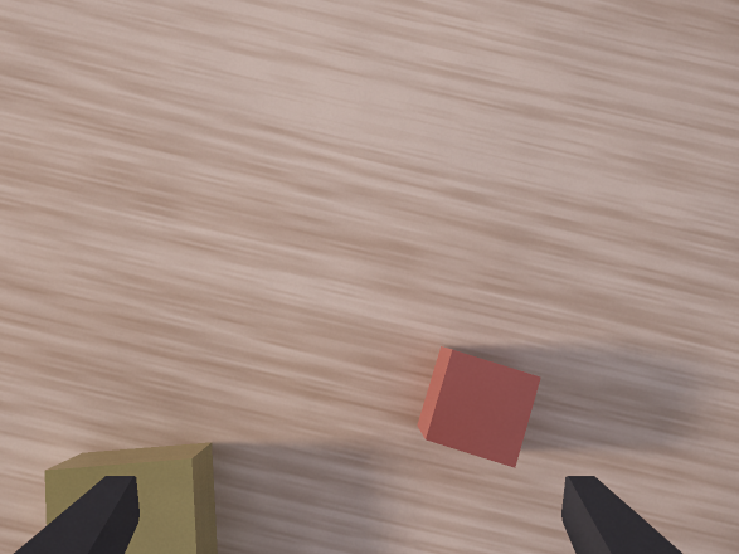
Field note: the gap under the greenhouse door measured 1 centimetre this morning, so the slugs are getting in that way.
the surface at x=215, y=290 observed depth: 24.7 centimetres
